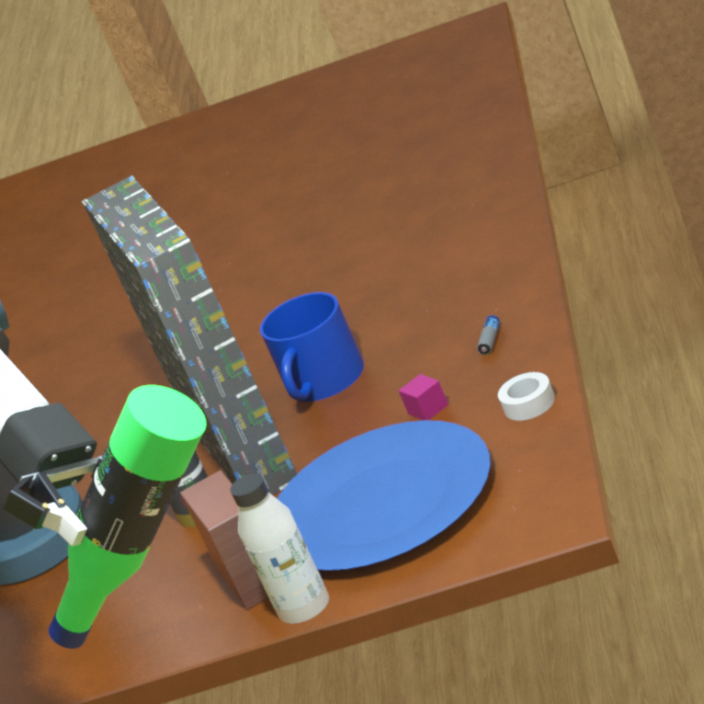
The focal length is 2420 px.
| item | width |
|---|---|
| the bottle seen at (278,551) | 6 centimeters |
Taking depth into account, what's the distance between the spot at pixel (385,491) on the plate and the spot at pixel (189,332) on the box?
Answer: approximately 30 centimeters
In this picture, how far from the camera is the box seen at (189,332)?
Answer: approximately 284 centimeters
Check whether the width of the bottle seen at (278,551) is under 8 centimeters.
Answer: yes
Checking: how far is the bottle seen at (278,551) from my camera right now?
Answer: approximately 267 centimeters
